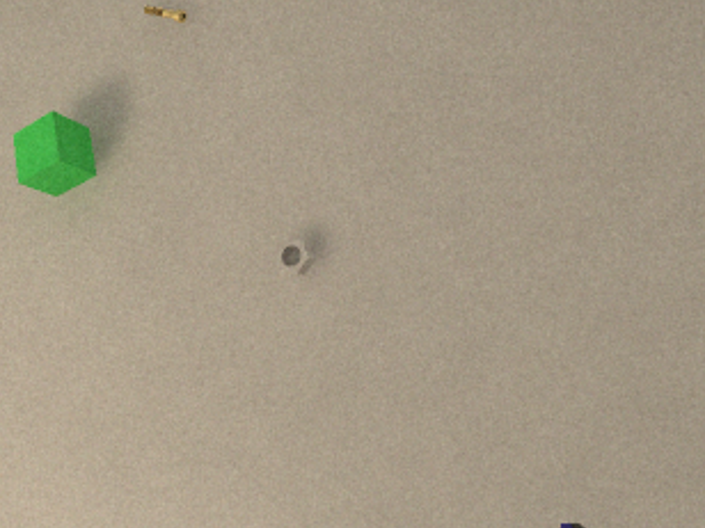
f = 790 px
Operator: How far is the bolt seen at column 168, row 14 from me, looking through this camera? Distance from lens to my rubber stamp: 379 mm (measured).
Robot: Roughly 537 mm from the viewpoint.
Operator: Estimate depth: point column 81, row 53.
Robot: The camera is 575 mm from point column 81, row 53.
